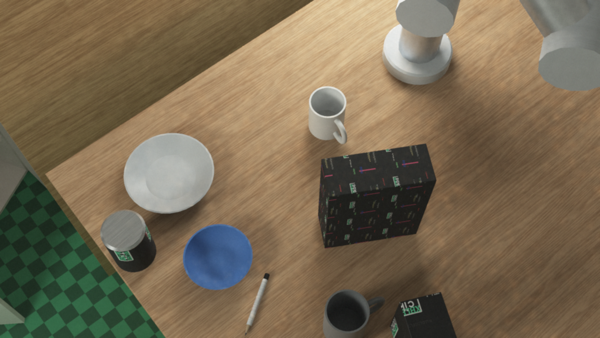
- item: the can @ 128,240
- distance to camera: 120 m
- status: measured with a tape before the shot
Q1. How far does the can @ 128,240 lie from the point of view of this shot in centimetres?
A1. That 120 m doesn't fit this picture. I'd estimate 118 cm.

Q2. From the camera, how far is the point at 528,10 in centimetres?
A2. 109.7 cm

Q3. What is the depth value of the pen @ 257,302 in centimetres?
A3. 123.7 cm

